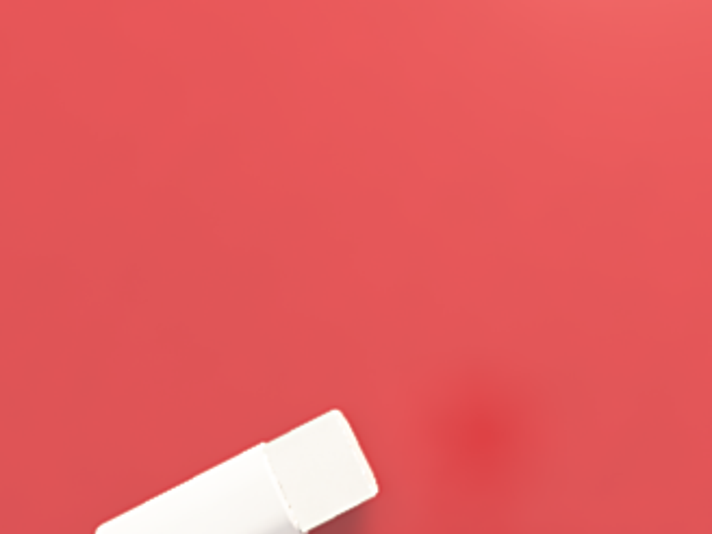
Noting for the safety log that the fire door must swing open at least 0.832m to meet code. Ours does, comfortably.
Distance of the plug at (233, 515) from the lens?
0.194m

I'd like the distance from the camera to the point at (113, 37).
0.236m

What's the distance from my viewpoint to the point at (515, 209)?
0.214m

